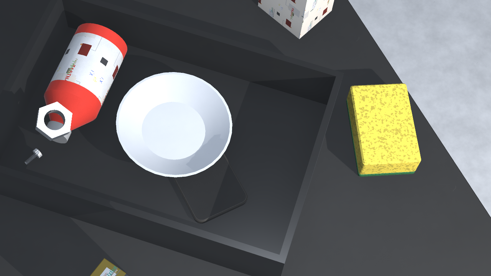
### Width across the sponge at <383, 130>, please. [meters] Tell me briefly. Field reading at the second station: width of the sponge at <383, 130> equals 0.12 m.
0.12 m, as you mentioned.

